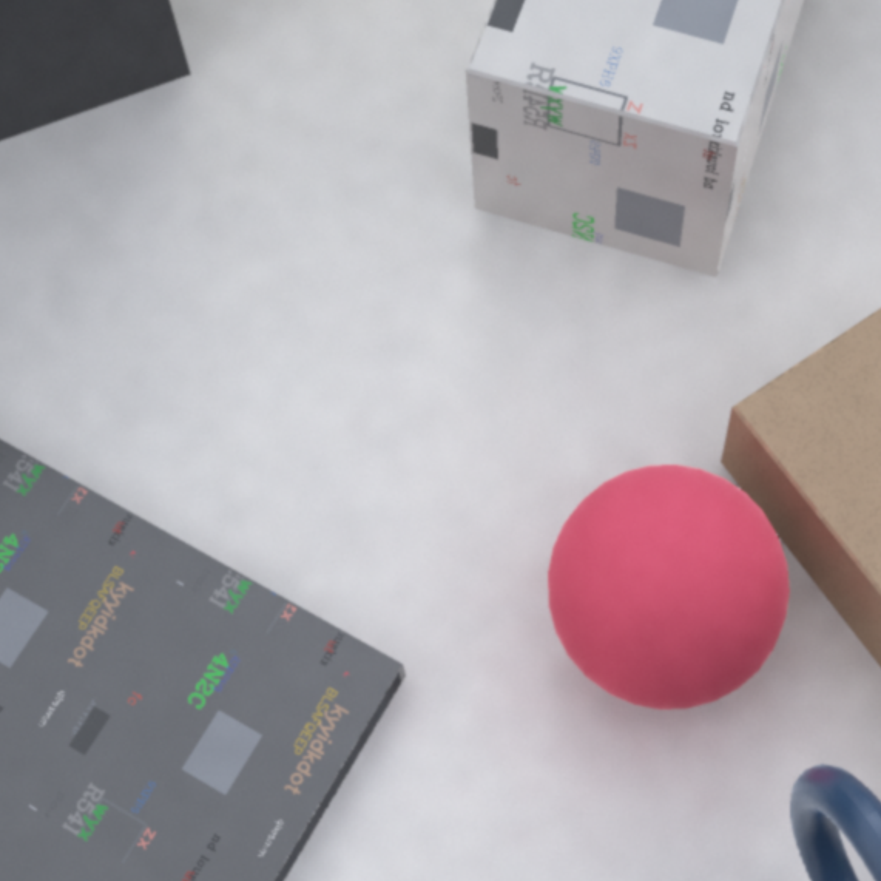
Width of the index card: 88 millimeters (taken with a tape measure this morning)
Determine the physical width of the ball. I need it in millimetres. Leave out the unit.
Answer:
55
